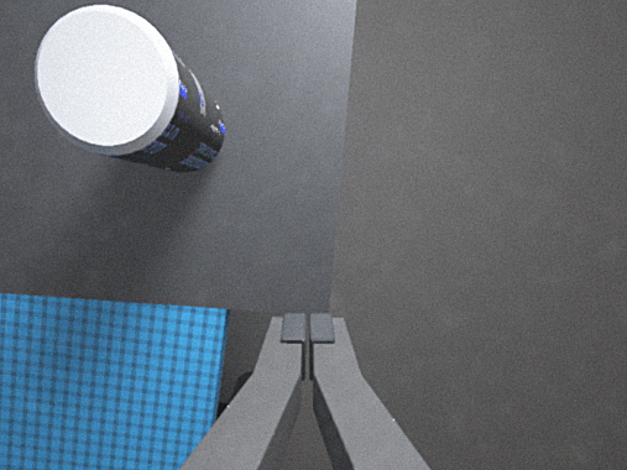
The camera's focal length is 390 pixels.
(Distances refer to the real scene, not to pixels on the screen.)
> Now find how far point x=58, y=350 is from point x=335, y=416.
0.328 m.
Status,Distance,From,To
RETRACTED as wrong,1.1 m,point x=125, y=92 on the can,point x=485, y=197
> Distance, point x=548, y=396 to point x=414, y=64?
0.98 m.
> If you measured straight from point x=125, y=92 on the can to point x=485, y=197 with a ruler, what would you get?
1.006 m.
